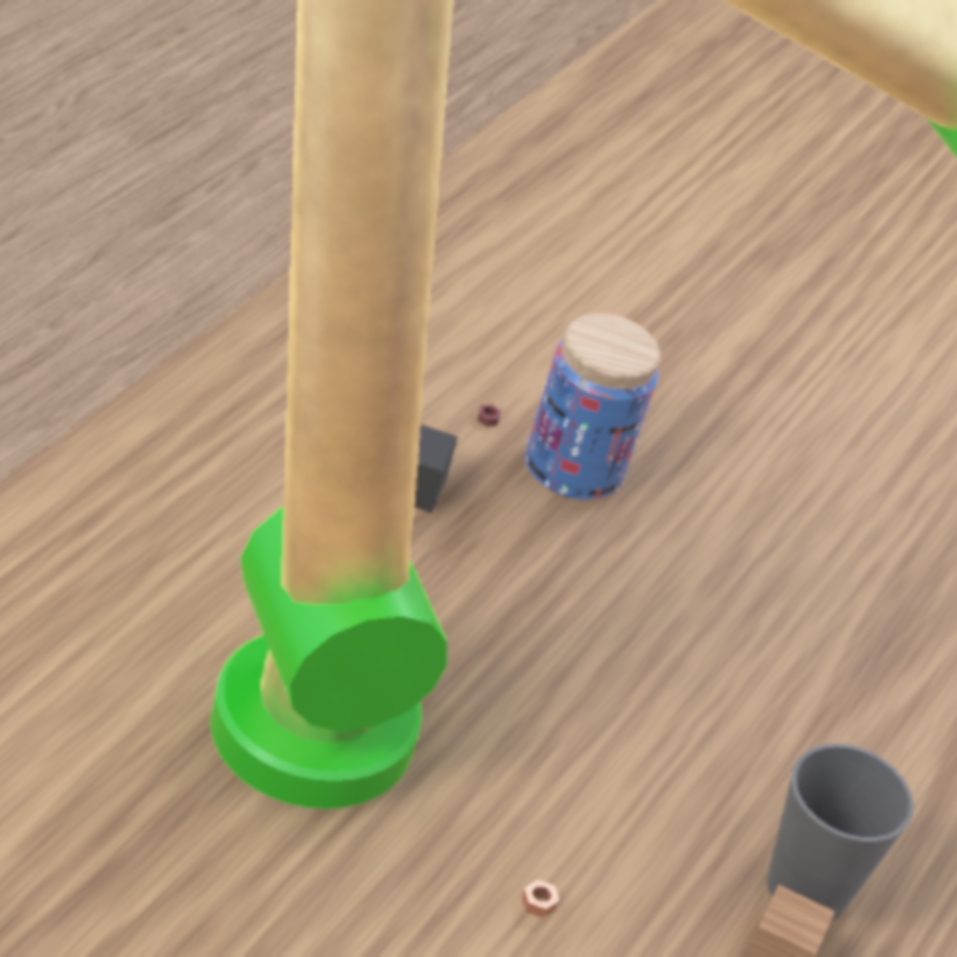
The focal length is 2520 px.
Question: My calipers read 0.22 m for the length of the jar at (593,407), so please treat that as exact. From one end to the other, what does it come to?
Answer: 0.22 m

